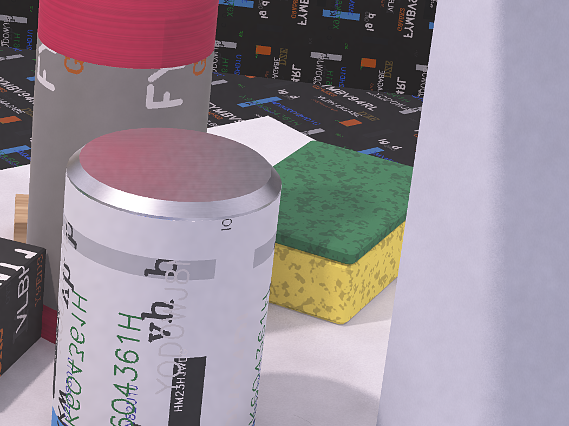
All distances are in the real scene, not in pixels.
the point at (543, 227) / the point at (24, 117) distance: 246.5 centimeters
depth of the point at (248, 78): 326 centimeters
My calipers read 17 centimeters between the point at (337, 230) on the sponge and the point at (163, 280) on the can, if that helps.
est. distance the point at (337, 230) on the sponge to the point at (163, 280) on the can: 17 centimeters
